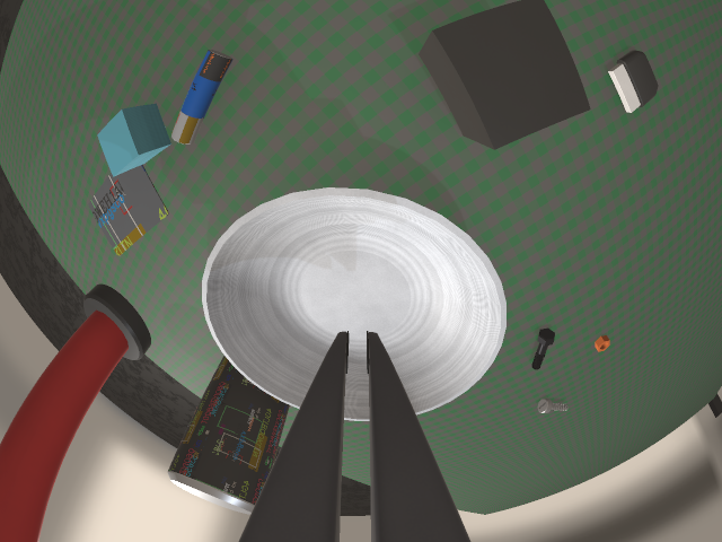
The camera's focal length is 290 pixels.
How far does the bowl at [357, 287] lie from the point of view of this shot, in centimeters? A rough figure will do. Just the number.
17
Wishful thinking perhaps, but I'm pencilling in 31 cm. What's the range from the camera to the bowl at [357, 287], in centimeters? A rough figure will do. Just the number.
17
